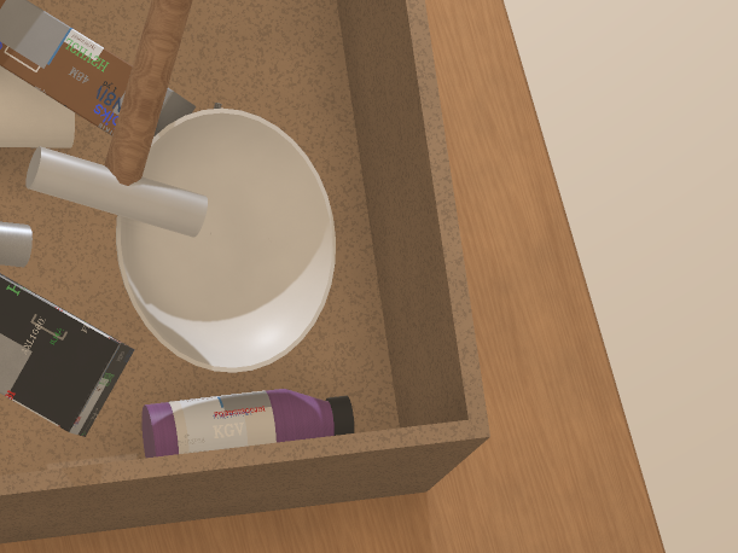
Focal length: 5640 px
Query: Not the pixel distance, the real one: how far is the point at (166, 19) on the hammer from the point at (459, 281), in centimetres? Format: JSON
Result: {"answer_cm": 24}
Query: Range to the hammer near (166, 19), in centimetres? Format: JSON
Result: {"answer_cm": 347}
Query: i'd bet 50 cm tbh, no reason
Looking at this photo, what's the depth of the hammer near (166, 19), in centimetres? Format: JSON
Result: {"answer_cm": 347}
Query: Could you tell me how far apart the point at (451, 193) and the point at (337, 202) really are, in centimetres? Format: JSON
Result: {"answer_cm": 22}
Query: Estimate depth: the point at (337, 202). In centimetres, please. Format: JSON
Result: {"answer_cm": 368}
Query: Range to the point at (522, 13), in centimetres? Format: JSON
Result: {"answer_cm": 438}
